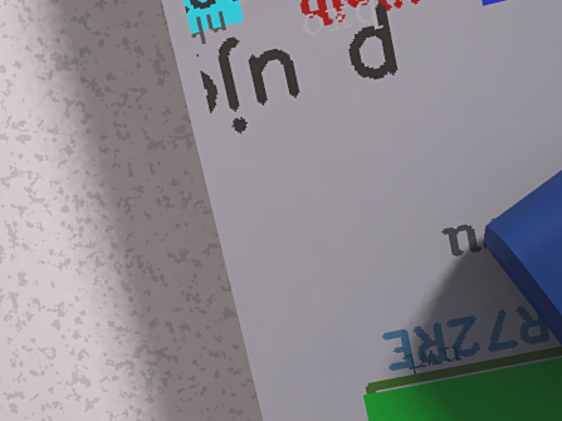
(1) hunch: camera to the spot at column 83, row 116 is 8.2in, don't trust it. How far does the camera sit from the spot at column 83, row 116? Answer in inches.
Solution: 6.3in
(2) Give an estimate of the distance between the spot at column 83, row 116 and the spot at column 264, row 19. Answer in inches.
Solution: 2in
